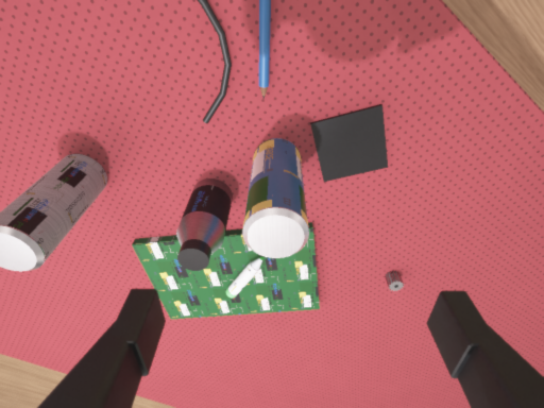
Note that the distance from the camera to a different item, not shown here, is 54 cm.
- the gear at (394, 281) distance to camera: 45 cm.
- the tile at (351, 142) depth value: 34.5 cm.
